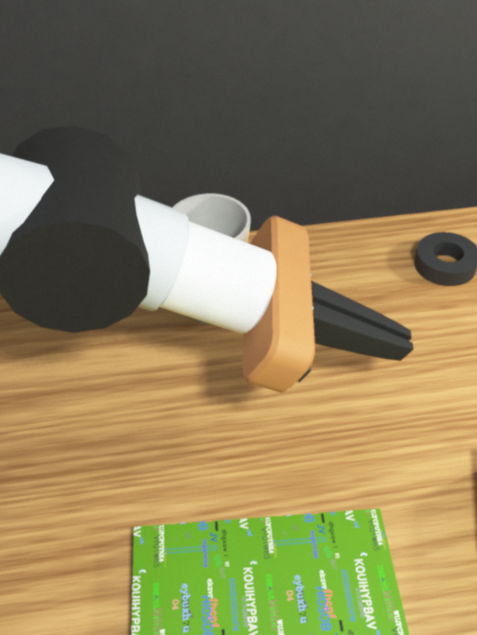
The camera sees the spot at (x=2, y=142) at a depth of 36.7 inches.
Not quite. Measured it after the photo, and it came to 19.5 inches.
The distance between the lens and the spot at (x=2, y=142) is 19.5 inches.
